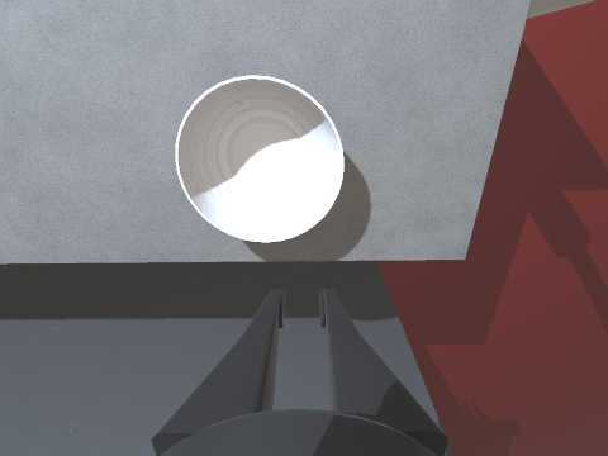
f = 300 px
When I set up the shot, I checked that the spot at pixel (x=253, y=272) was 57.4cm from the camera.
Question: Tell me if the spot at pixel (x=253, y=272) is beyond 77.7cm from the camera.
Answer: nope

